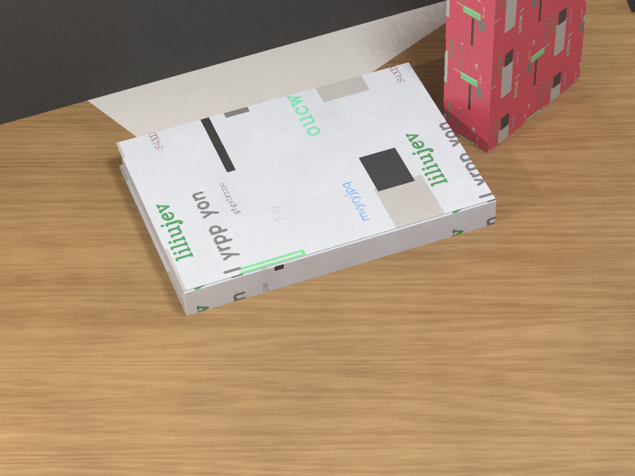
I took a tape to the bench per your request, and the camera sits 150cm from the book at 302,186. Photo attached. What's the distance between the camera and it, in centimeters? 150 cm.
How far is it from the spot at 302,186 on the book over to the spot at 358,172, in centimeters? Approx. 4.6 cm.
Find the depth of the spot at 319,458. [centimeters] Approx. 135.1 cm.
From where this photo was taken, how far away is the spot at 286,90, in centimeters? Approx. 161.7 cm.
